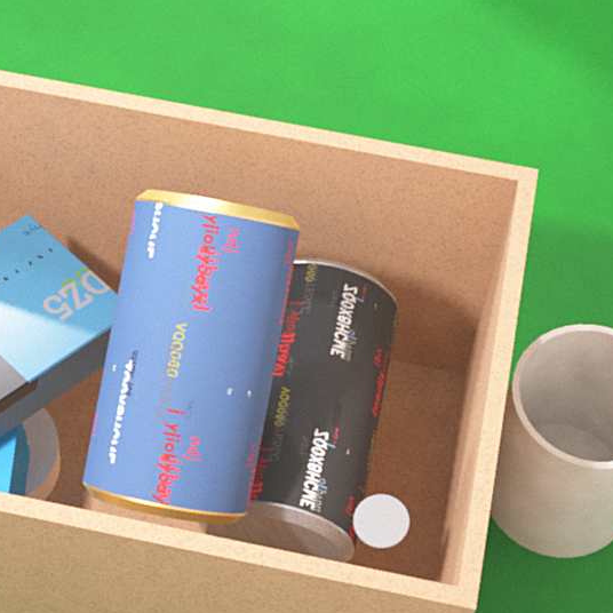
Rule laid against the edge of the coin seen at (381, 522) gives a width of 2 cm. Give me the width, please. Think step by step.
Real size = 2.0 cm (from the question)
Answer: 2.0 cm
